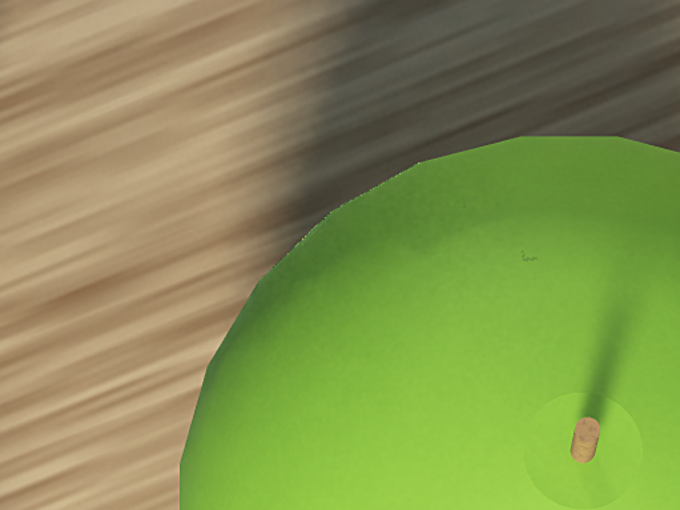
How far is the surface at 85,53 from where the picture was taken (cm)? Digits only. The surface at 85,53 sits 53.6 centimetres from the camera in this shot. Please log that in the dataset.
53.6
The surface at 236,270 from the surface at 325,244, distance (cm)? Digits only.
5.2
